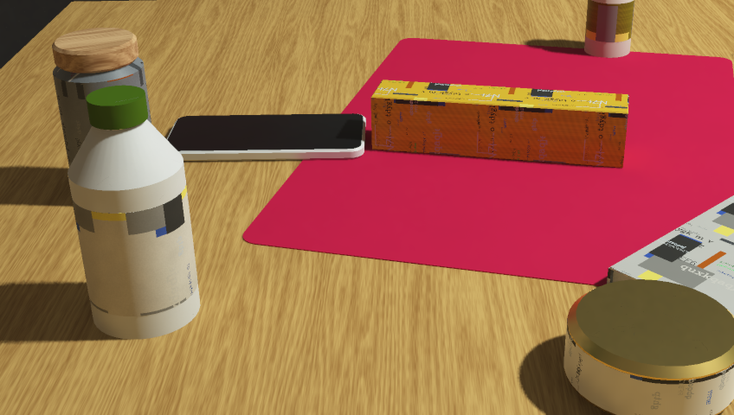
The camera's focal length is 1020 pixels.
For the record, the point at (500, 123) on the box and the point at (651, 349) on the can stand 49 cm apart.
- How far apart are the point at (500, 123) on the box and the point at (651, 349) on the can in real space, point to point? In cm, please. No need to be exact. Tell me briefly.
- Based on your figure, 49 cm.
